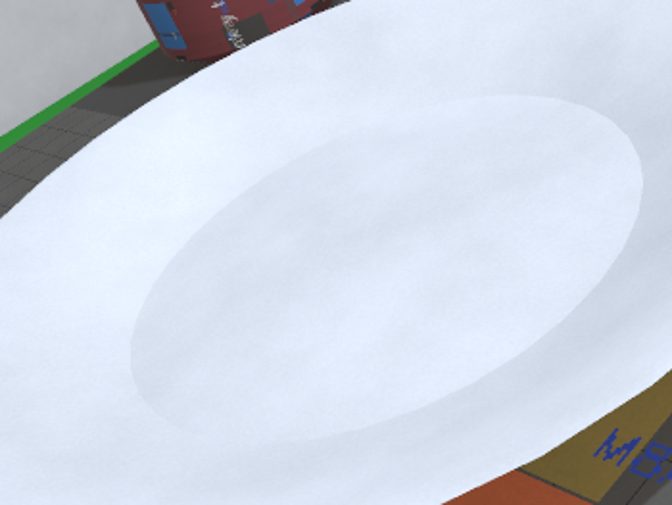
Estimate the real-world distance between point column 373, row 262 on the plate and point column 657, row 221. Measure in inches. 2.7 inches
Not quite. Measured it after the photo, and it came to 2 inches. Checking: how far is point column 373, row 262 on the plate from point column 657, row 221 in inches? 2 inches
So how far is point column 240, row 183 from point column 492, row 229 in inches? 2.8 inches
